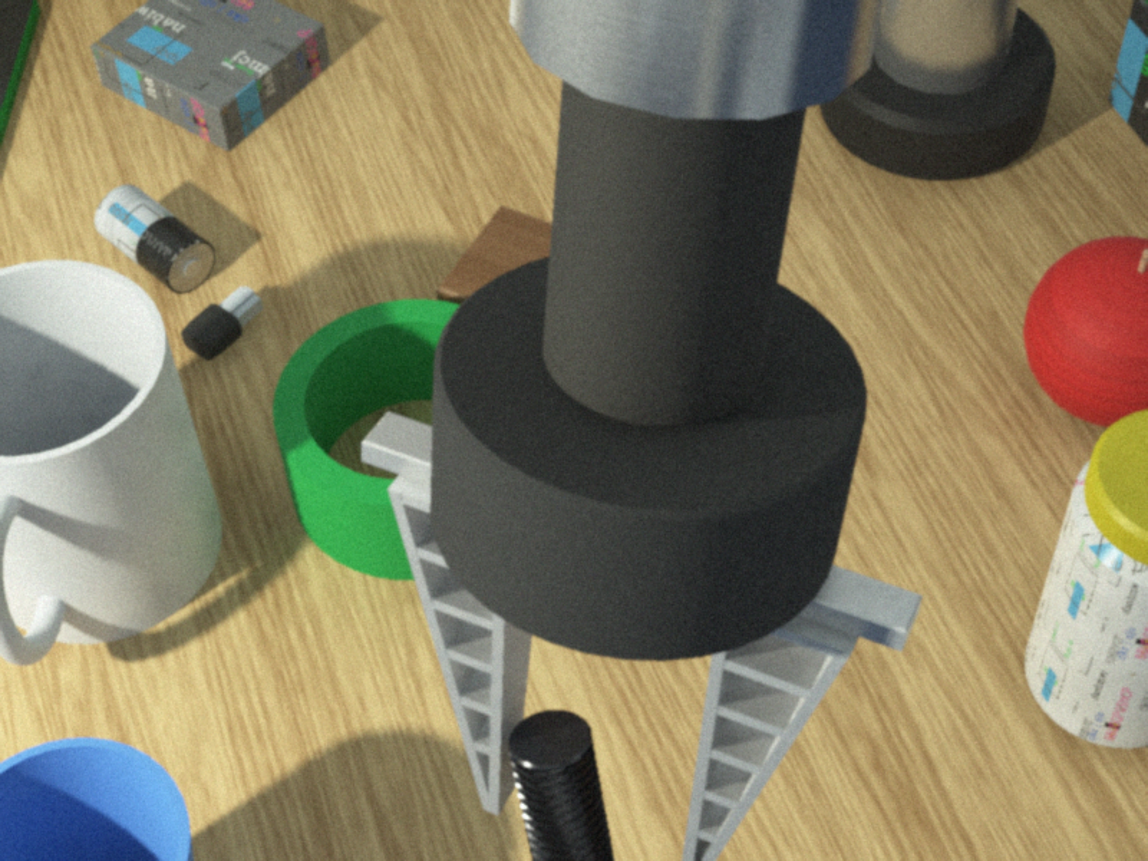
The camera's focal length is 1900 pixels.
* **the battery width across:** 25 millimetres.
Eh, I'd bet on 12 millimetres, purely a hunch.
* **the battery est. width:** 25 millimetres.
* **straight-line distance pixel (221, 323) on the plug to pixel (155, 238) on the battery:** 49 millimetres.
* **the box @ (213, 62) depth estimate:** 862 millimetres.
